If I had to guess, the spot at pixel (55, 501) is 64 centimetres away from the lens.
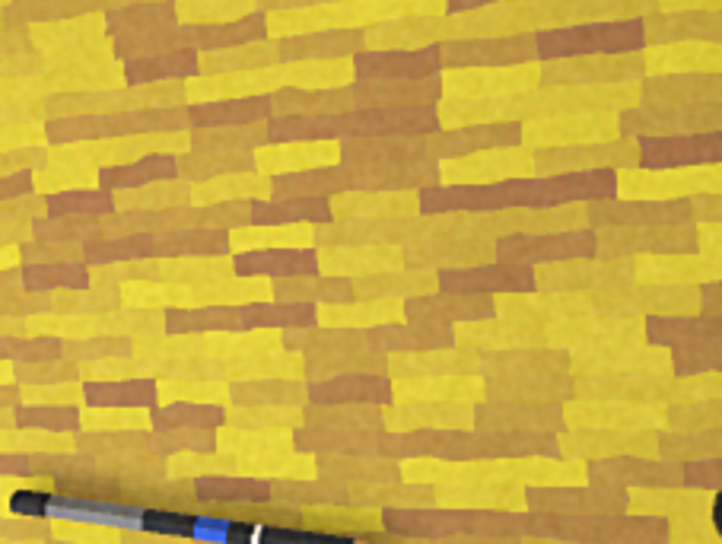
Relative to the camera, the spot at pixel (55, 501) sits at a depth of 31.3 centimetres.
